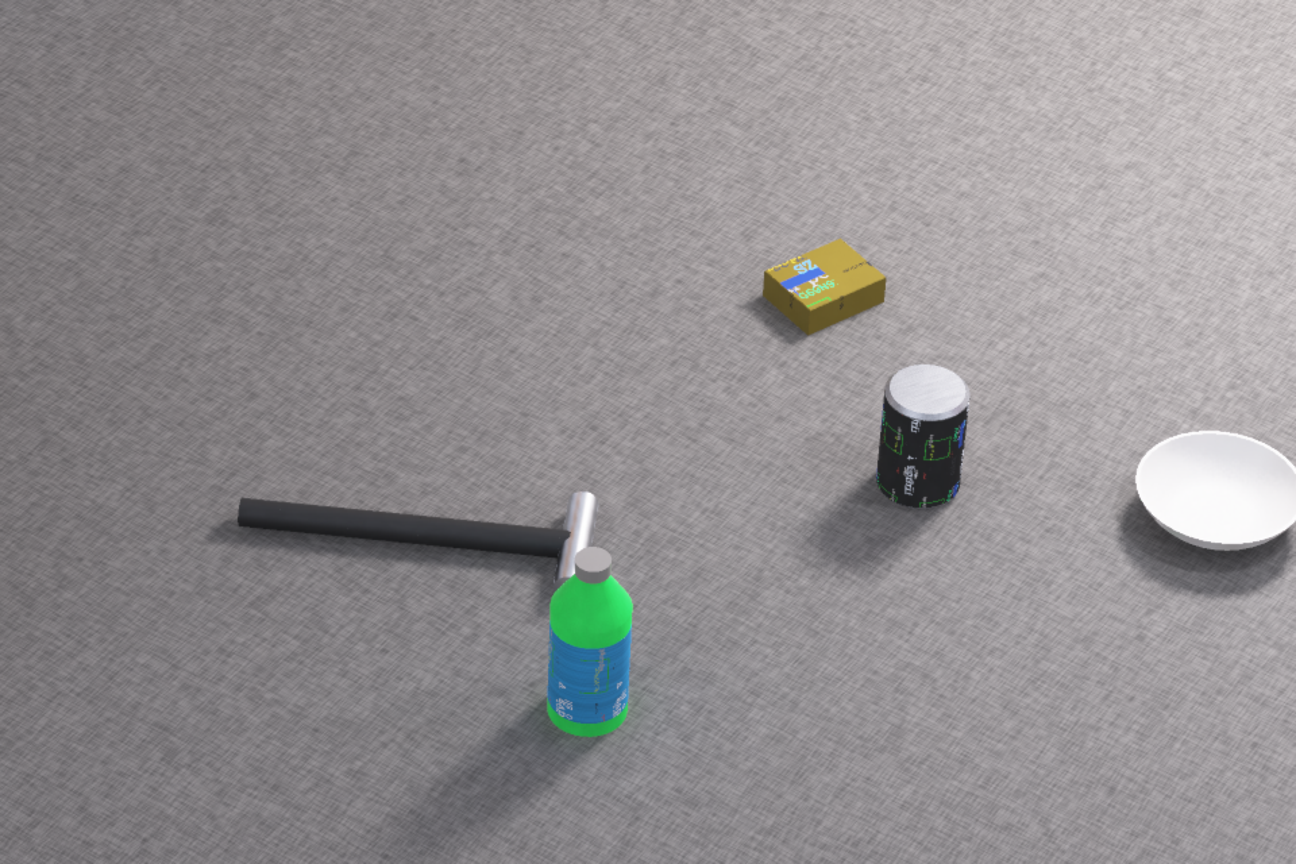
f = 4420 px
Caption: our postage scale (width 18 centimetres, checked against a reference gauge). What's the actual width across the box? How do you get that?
Depth ≈ 406.1 cm
Edge pixels: (777, 307), (871, 266)
Size in pixels = √((871 − 777)² + (307 − 266)²) = 103 px
True size = depth × size in pixels / focal length = 406.1 × 103 / 4420 = 9.5 cm
